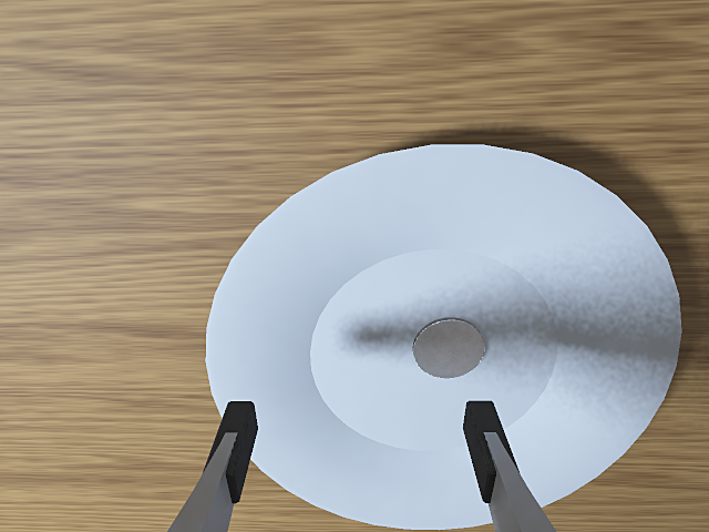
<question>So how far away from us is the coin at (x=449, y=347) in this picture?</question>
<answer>~15.6 cm</answer>
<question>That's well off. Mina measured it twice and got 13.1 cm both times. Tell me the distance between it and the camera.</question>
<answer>13.1 cm</answer>
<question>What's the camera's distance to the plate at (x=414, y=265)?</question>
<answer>~12.2 cm</answer>
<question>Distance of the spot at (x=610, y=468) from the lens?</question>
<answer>~15.8 cm</answer>
